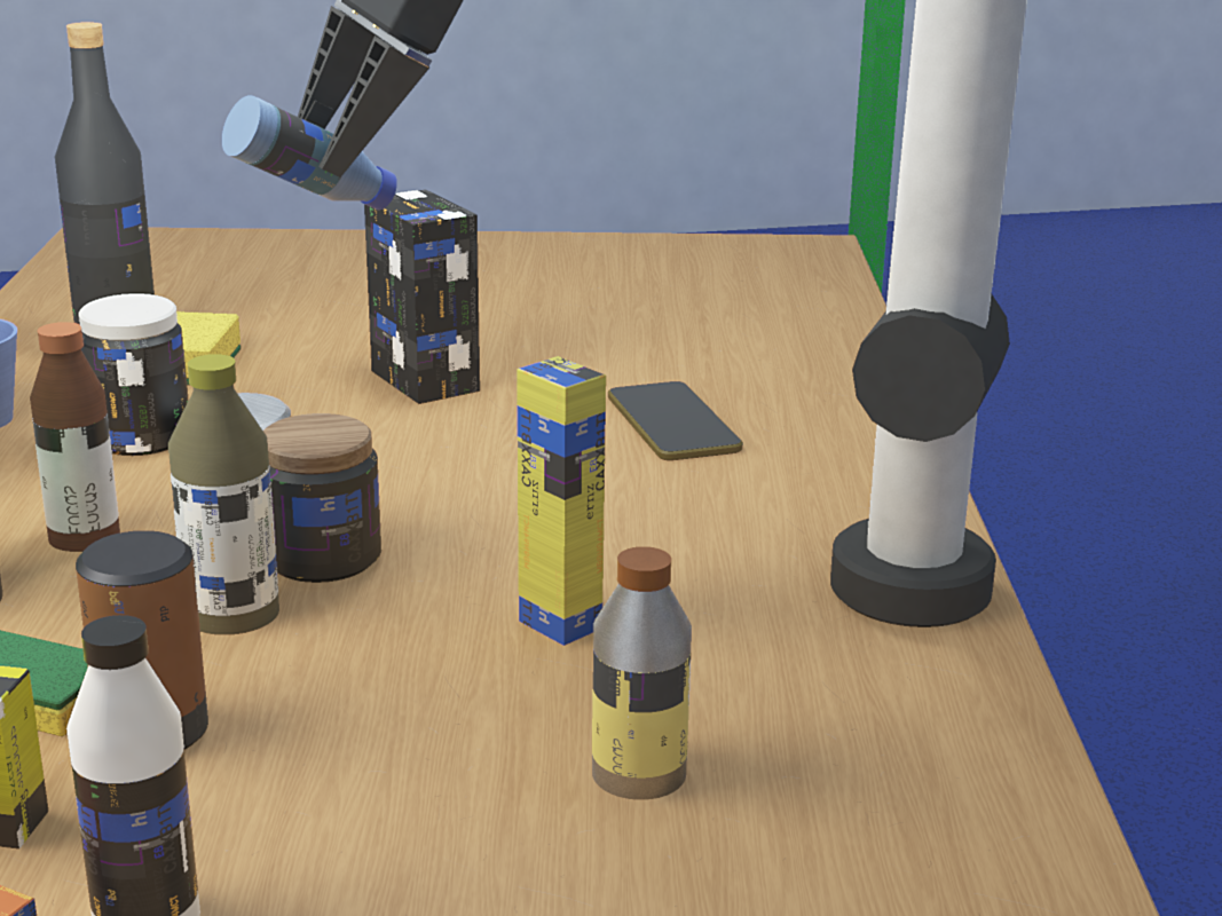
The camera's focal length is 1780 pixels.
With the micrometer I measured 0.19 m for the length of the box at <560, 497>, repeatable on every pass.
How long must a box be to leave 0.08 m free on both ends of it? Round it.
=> It works out to 0.35 m.
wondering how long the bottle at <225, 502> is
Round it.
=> It's 0.19 m long.
